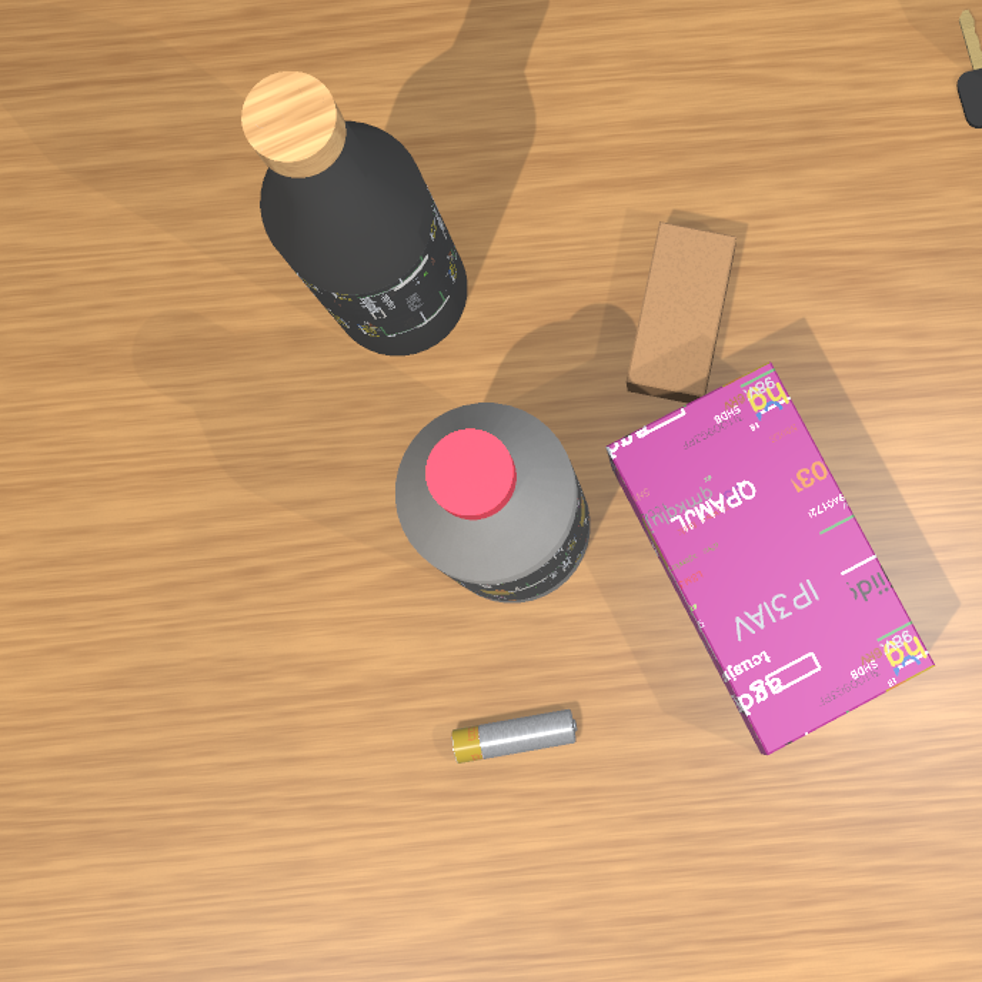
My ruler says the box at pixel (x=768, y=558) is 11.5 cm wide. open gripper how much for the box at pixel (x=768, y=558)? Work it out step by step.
Physical size = 11.5 cm (given)
There's nothing to calculate: the width is 11.5 cm.
